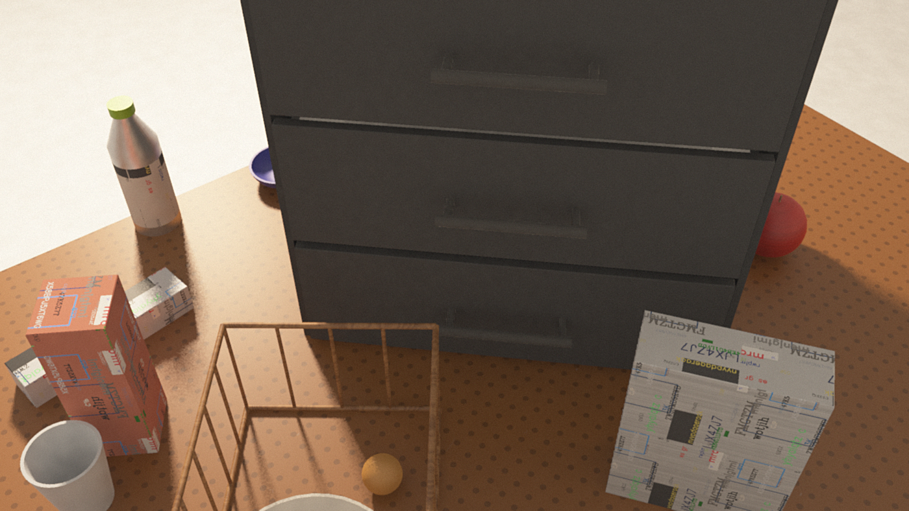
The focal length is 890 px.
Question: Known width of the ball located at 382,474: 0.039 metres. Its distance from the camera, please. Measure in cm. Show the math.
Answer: Physical size = 3.9 cm (your figure)
Opposite edges: (361, 474), (402, 474)
Size in pixels = 402 - 361 = 41 px
Distance from the camera = focal length * physical size / size in pixels = 890 * 3.9 / 41 = 84.7 cm
